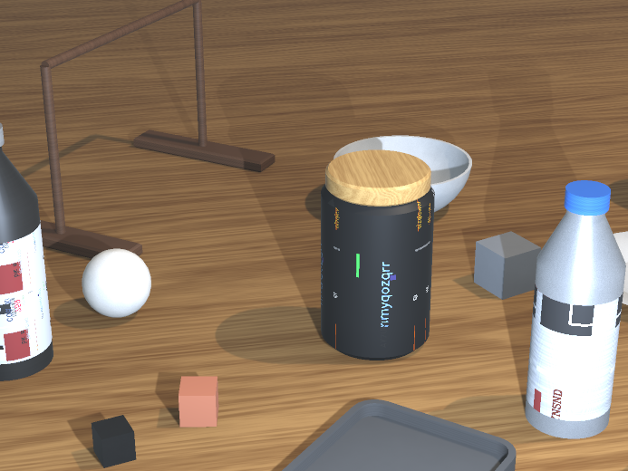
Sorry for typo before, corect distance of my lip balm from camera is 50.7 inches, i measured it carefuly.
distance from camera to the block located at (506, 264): 44.2 inches
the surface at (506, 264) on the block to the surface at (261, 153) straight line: 14.9 inches
